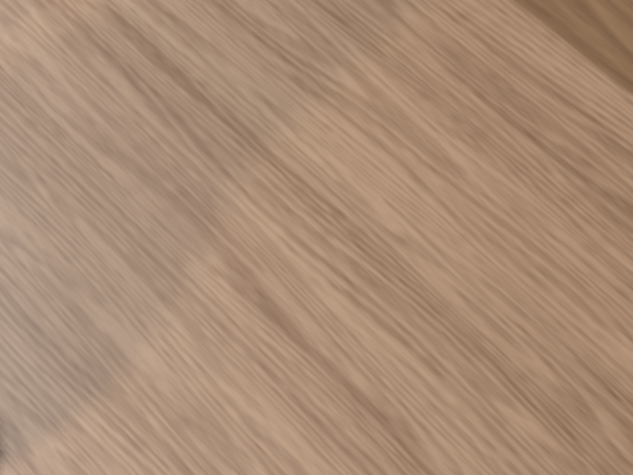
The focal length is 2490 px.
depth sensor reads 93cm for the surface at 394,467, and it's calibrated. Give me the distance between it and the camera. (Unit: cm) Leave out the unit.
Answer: 93
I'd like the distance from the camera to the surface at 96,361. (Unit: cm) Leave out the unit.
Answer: 96.5
